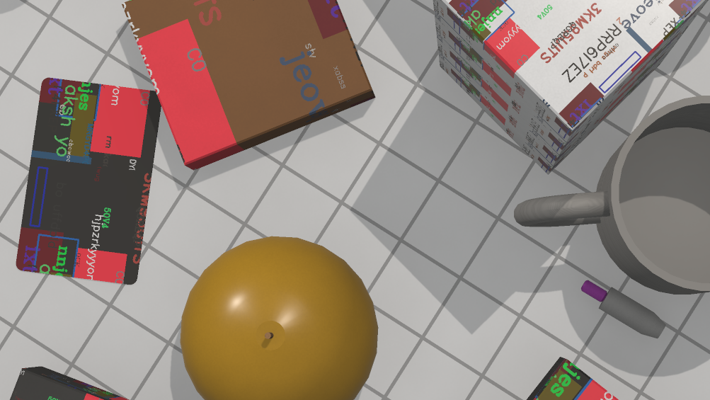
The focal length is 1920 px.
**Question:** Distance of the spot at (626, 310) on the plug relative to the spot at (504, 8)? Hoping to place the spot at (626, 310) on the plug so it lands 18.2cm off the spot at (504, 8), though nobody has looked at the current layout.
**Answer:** approx 21.8cm

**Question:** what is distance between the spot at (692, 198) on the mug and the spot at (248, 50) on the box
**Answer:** Close to 20.2cm.

